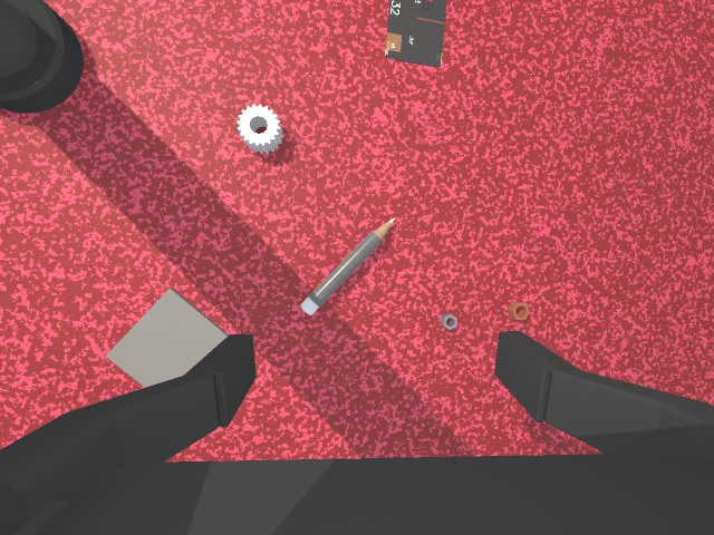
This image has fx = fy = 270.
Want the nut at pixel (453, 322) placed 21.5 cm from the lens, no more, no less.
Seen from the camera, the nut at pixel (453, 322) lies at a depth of 26 cm.
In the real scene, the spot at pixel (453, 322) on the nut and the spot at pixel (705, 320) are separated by 28.6 cm, point to point.
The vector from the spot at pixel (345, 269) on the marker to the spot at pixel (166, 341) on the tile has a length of 16.3 cm.
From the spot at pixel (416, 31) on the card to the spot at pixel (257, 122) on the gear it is 17.2 cm.
